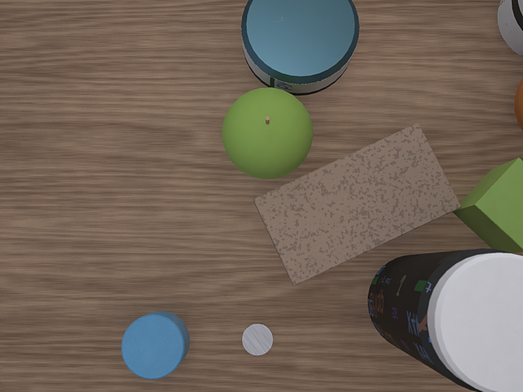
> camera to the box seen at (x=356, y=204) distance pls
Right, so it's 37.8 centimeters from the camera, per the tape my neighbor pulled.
37.8 centimeters
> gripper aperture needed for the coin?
Approx. 2.2 centimeters
